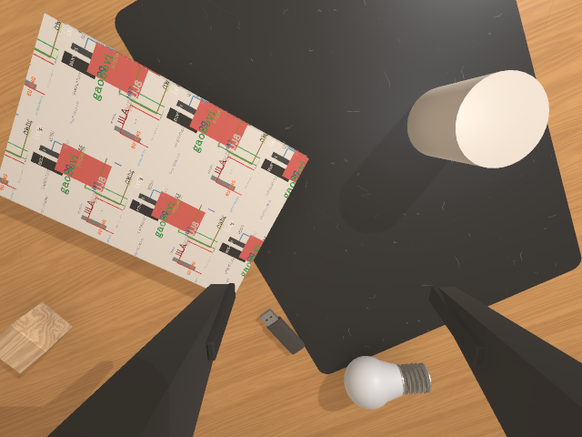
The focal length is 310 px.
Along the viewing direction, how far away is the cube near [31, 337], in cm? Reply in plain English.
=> Roughly 25.4 cm.
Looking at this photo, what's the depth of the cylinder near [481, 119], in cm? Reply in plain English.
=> Depth: 17.5 cm.
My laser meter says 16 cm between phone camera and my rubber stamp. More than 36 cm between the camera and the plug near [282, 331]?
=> No.
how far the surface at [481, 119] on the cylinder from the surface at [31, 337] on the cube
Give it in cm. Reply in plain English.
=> Approximately 36.3 cm.
